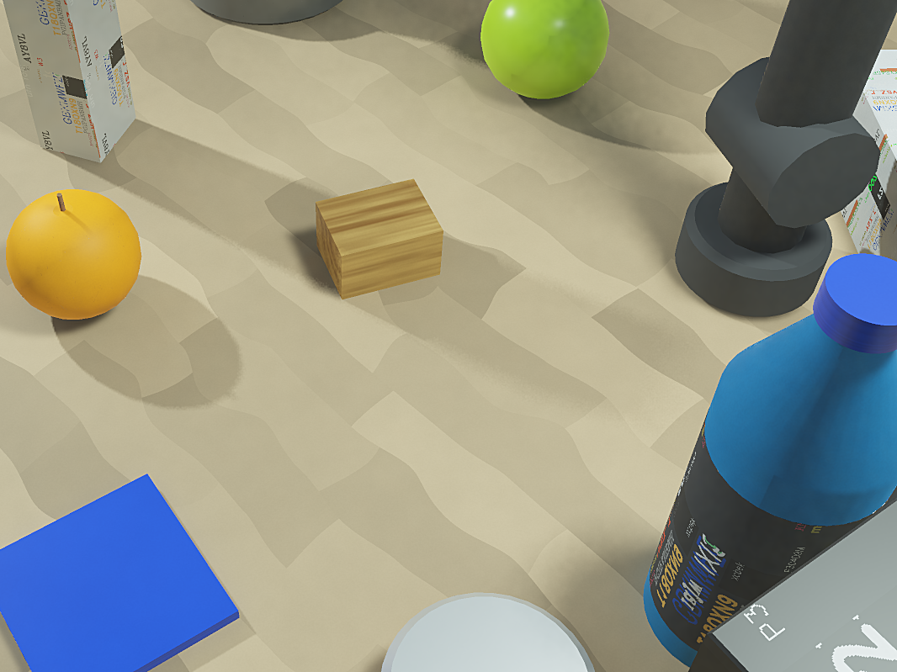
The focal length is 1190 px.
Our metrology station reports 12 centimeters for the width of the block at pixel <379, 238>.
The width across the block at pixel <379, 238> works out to 12 centimeters.
